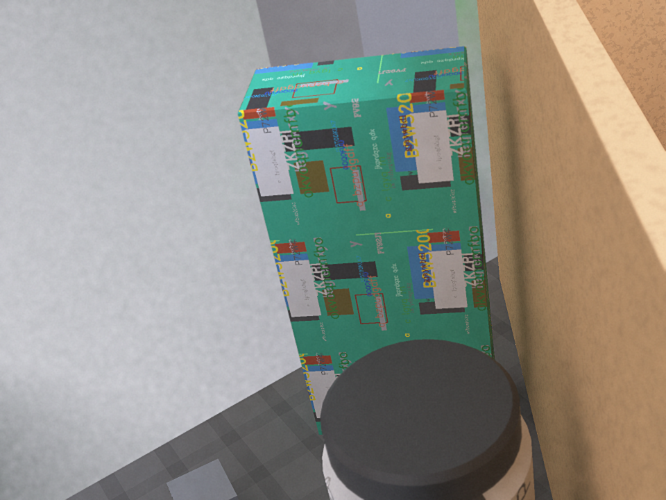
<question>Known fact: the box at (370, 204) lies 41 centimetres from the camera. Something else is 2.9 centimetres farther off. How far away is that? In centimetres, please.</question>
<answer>43.9</answer>
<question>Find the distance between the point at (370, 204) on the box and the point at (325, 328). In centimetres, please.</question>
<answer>7.8</answer>
